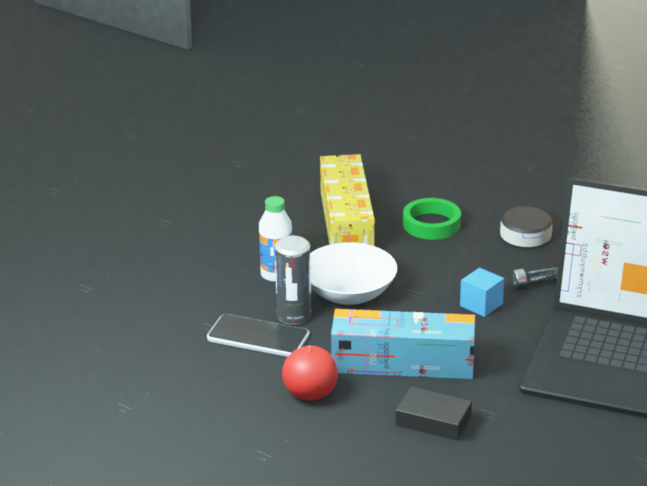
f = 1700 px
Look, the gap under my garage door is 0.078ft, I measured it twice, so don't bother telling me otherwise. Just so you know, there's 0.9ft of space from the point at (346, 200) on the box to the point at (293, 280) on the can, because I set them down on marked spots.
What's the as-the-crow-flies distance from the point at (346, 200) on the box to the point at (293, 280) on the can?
Straight line: 0.9ft.

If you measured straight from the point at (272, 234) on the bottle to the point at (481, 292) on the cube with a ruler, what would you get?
I get 1.1ft.

